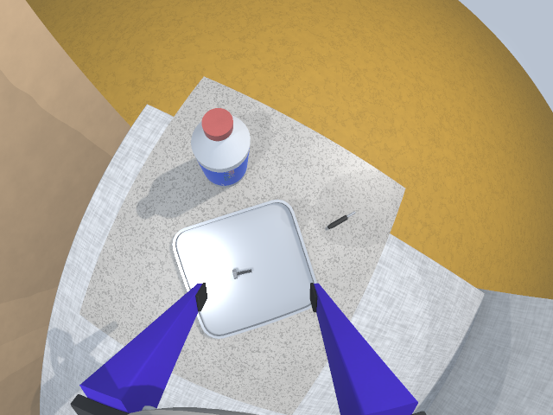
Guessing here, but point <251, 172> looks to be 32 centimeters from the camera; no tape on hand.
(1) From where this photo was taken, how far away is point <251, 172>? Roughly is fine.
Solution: 38 centimeters
